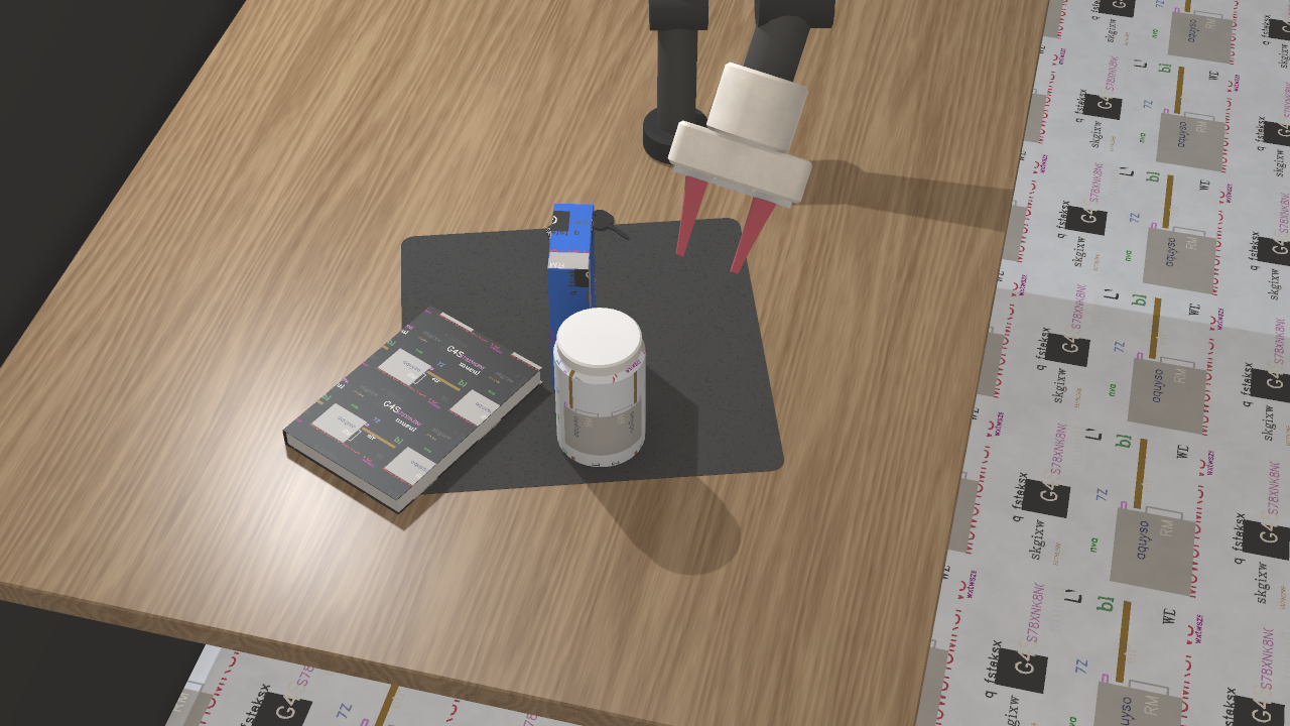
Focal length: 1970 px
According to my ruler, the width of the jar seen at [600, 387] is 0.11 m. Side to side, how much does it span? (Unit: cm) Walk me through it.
Real span = 11.0 cm, as given
So the width is 11.0 cm.
